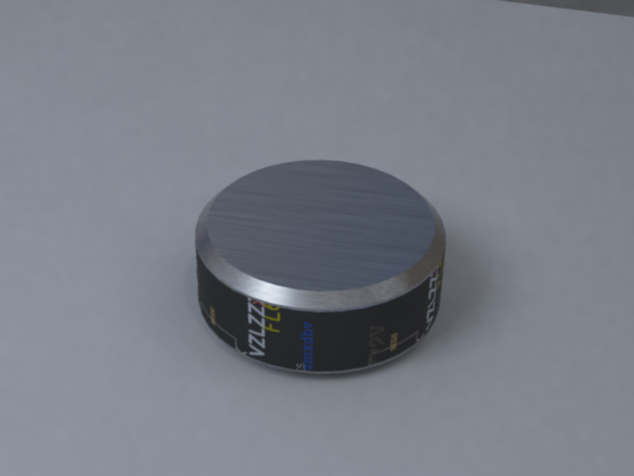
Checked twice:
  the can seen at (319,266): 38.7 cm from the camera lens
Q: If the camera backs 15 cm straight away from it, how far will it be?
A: 53.7 cm
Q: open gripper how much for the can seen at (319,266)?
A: 8.1 cm
